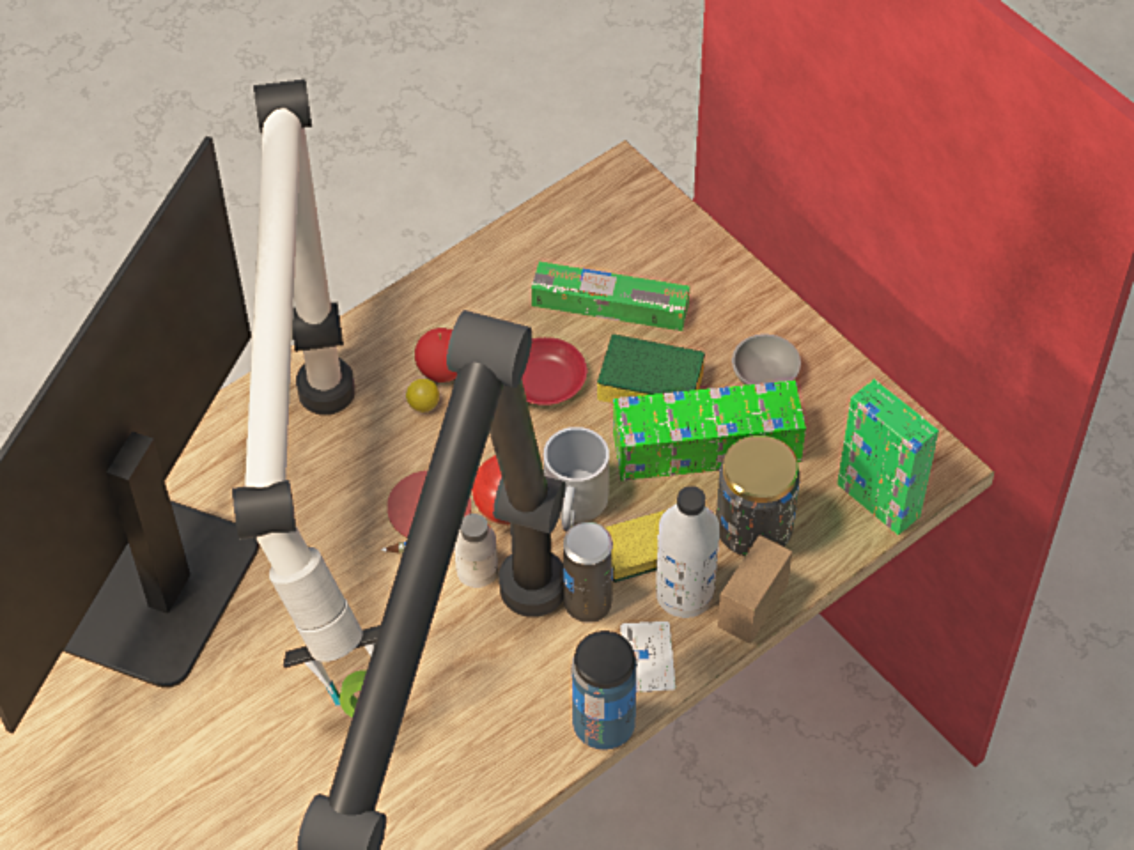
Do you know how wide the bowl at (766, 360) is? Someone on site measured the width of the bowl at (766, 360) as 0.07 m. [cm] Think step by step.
True size = 7.0 cm, as given
So the width is 7.0 cm.
